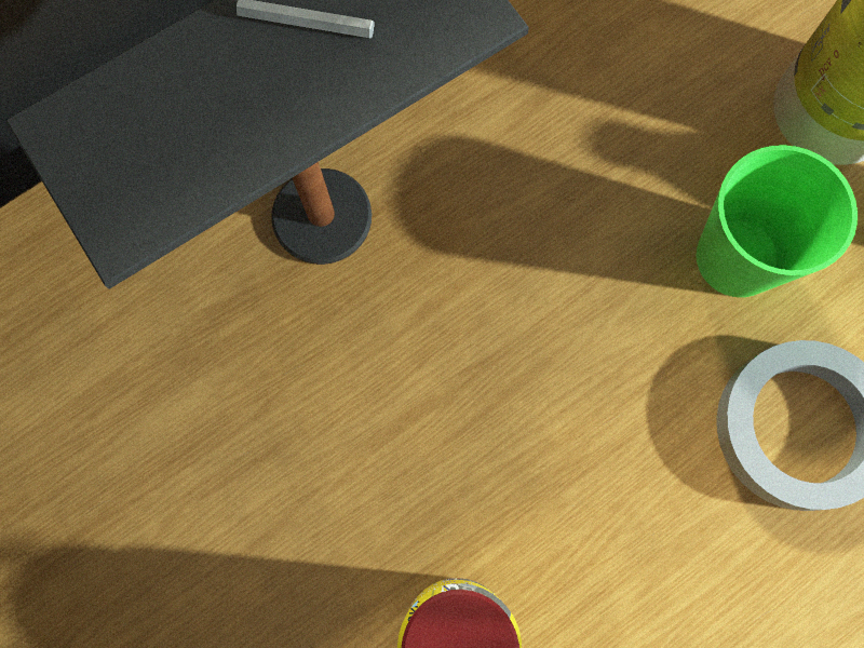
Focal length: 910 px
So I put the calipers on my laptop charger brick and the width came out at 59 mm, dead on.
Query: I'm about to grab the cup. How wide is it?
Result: 97 mm
